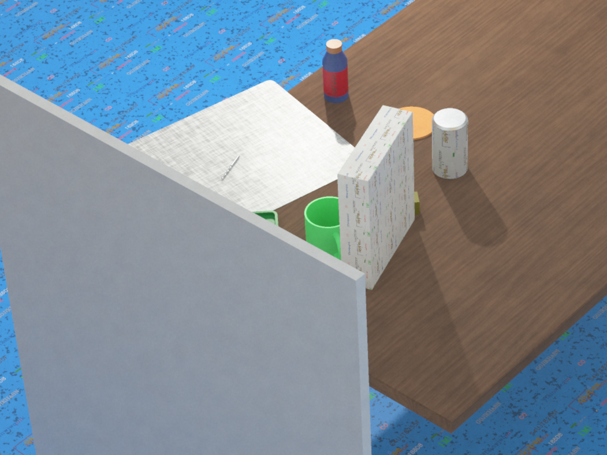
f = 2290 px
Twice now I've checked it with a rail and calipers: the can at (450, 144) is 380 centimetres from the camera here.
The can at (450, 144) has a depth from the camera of 380 centimetres.
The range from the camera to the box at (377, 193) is 356 centimetres.
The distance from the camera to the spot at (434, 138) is 381 centimetres.
